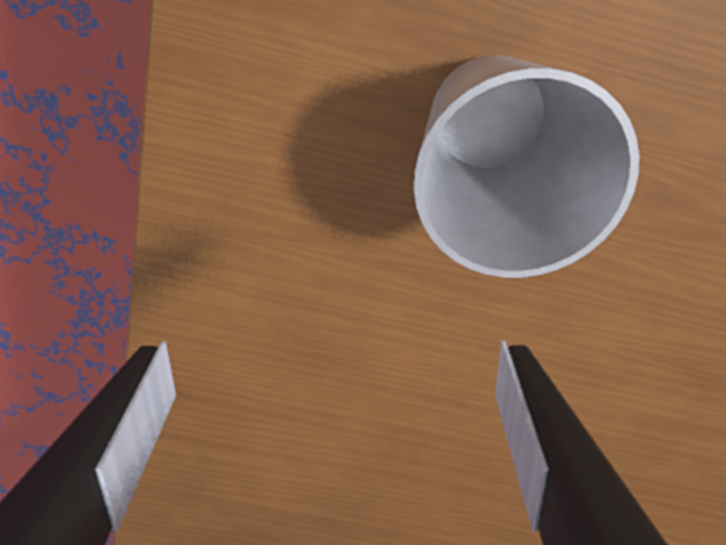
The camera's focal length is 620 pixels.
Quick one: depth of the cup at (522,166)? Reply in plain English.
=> It's about 305 mm away.
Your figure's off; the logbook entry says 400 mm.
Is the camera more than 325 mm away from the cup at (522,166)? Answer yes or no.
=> Yes.
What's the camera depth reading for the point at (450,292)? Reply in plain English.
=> It's 470 mm away.
